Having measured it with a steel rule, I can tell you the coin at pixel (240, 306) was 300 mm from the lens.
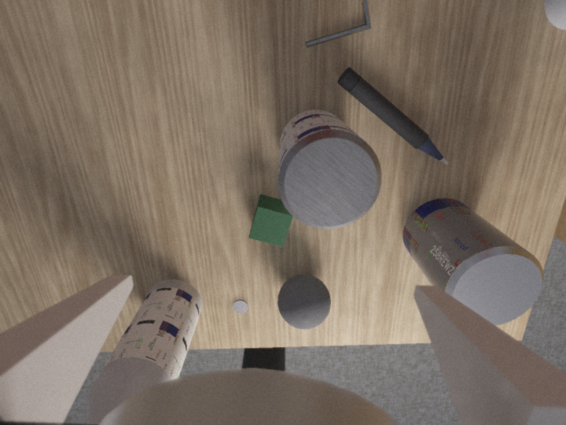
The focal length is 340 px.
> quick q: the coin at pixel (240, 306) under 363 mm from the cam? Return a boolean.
true
